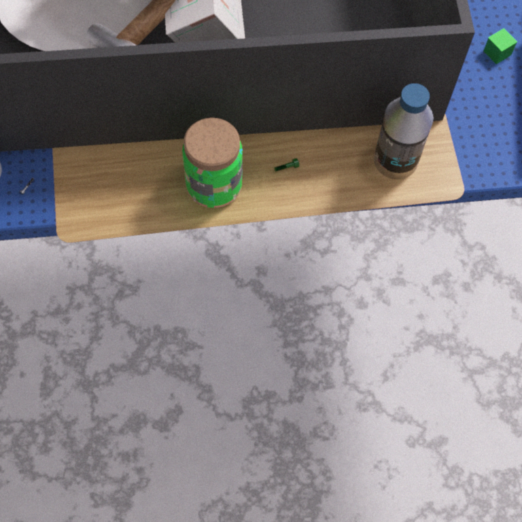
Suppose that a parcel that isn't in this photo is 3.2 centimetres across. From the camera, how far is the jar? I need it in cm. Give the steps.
True span ≈ 6.3 cm
Endpoints: (183, 162), (241, 162)
Span in the image = 241 - 183 = 58 px
Focal length ≈ 920 px
Depth = focal length * true span / span in the image = 920 * 6.3 / 58 = 99.9 cm
